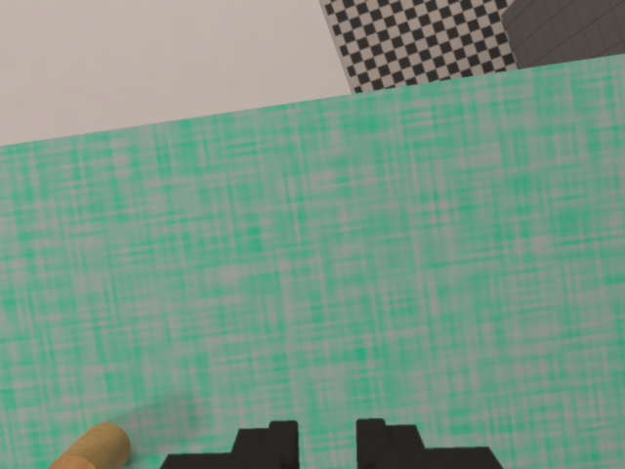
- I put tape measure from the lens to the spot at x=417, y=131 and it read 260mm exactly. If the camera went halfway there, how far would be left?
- 130mm.
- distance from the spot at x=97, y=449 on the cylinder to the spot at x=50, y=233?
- 99mm.
